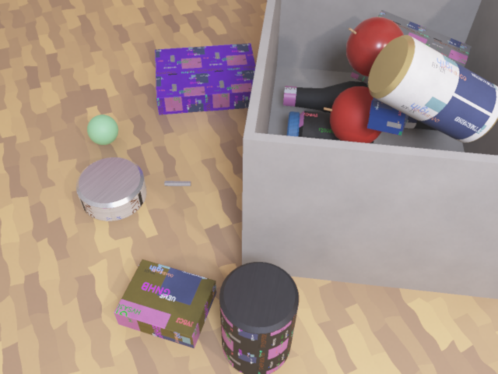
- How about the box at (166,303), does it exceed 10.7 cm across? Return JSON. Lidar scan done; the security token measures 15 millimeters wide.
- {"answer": false}
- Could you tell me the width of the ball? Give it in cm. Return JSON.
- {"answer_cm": 4.1}
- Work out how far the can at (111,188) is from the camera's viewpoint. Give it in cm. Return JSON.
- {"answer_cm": 66.2}
